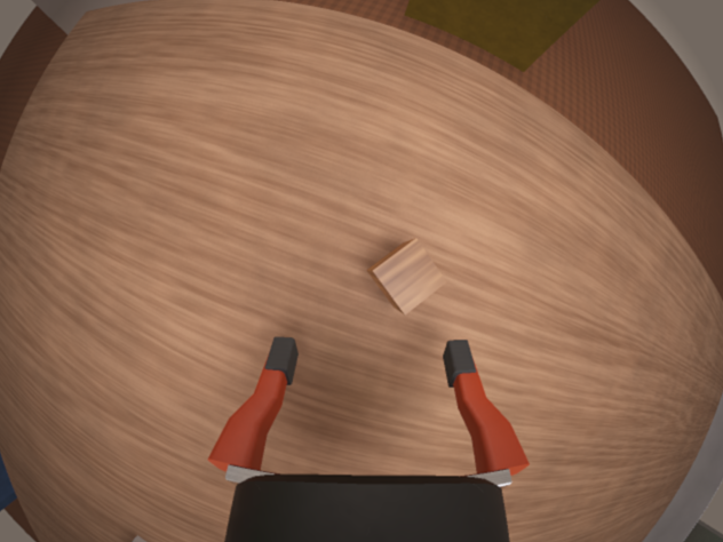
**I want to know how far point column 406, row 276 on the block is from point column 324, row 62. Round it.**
~15 cm

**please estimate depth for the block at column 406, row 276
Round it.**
That's 13 cm.

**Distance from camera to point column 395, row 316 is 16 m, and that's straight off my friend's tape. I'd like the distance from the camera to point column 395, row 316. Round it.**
That 16 m doesn't fit this picture. I'd estimate 16 cm.

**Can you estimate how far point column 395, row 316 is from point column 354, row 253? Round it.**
About 4 cm.

